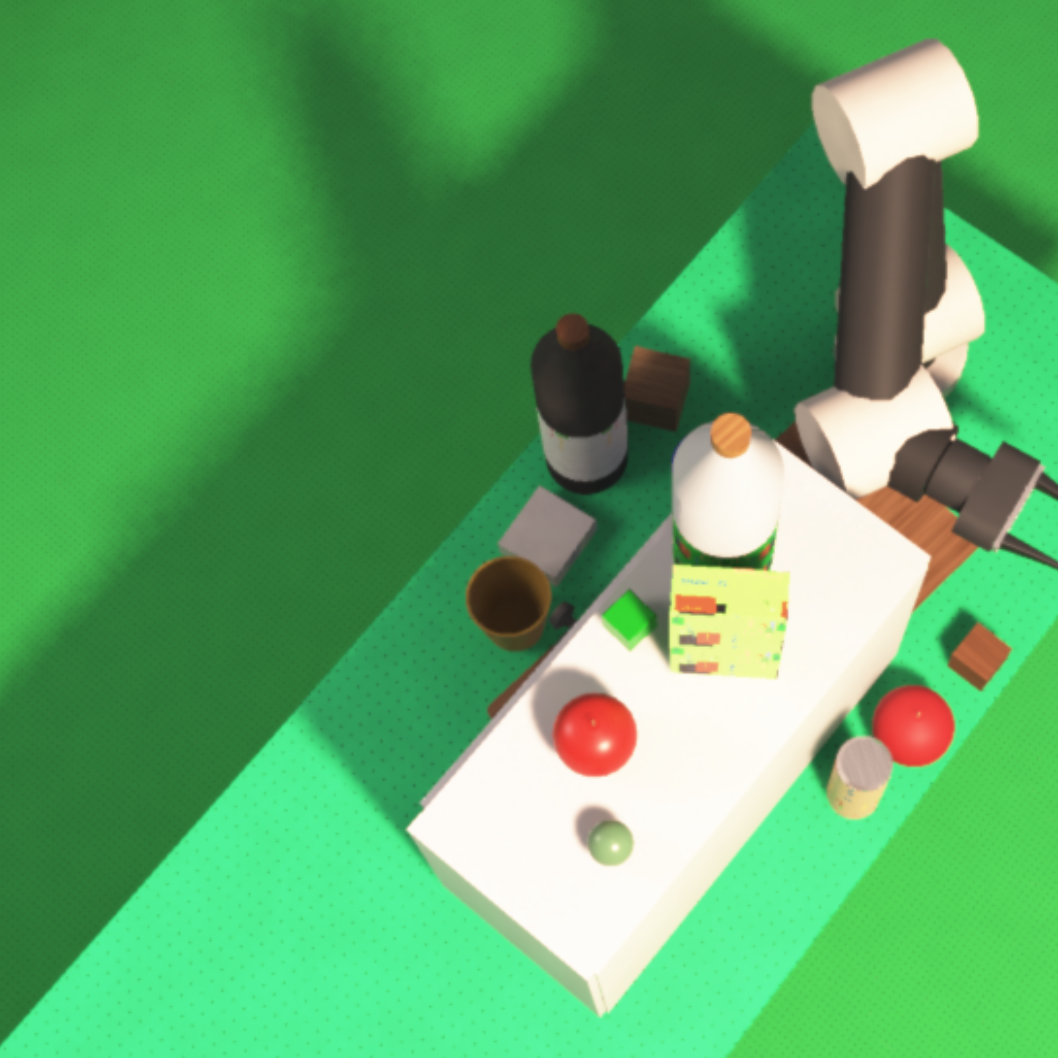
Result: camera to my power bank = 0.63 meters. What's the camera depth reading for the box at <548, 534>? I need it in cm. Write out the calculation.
Real size ≈ 7.4 cm
Opposite edges: (518, 516), (576, 555)
Apparent size = sqrt((576 - 518)^2 + (555 - 516)^2) = 70 px
Focal length ≈ 1970 px
Distance from the camera = focal length * real size / apparent size = 1970 * 7.4 / 70 = 208.3 cm
